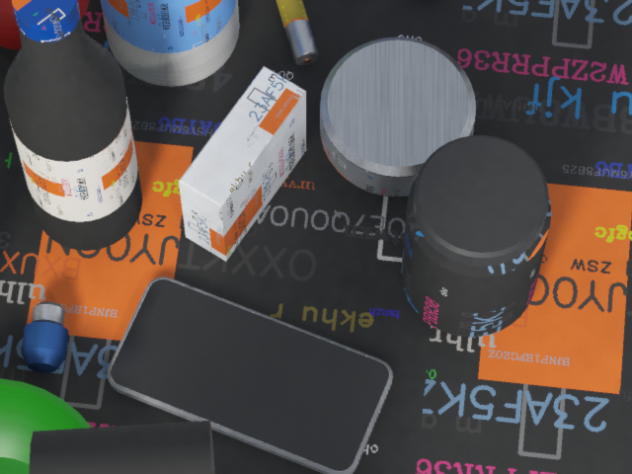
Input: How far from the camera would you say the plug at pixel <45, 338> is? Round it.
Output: 123 cm
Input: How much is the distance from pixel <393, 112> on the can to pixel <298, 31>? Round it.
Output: 8 cm
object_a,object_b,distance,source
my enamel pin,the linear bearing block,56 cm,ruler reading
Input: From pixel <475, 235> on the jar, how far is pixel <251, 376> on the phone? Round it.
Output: 16 cm
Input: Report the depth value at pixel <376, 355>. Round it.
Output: 125 cm
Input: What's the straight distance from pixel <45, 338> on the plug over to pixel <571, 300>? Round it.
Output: 28 cm
